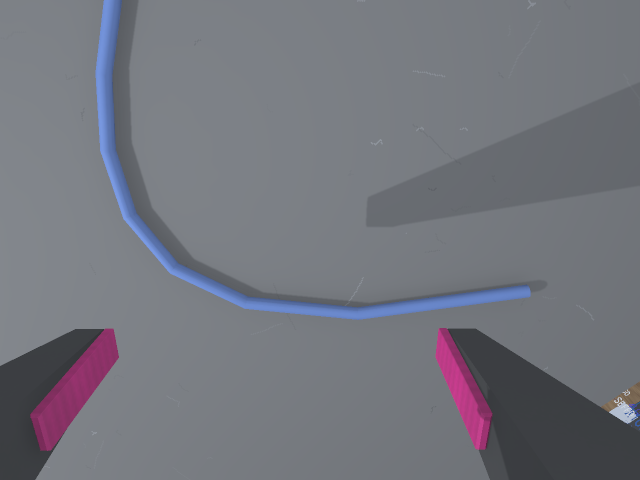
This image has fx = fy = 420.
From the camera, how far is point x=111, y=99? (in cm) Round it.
13 cm
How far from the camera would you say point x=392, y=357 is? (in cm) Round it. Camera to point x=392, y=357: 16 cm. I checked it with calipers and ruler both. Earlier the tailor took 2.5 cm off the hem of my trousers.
16 cm
